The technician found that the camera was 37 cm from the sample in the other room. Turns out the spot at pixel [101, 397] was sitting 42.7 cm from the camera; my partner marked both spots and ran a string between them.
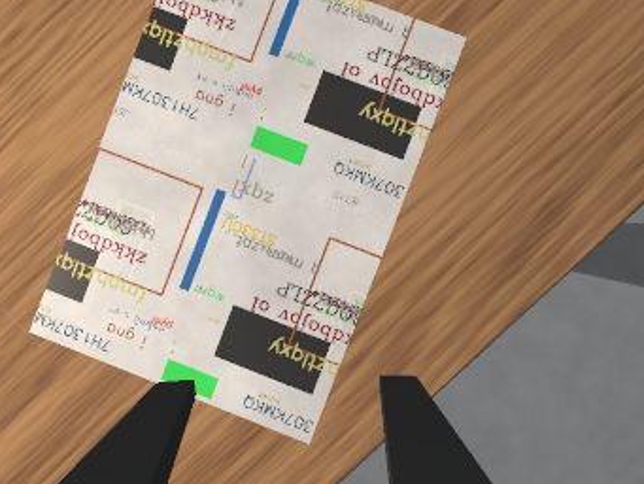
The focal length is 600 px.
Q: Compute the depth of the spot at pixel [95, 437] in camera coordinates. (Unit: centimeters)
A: Depth: 42.8 cm.
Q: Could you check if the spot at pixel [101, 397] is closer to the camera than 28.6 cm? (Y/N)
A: N
